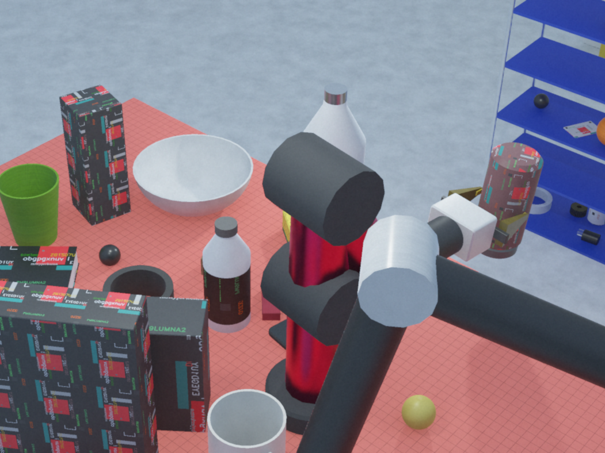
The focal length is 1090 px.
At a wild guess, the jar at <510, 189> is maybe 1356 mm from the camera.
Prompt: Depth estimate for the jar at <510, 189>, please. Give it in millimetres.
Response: 1432 mm

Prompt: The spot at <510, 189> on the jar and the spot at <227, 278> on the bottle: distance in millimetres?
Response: 389 mm

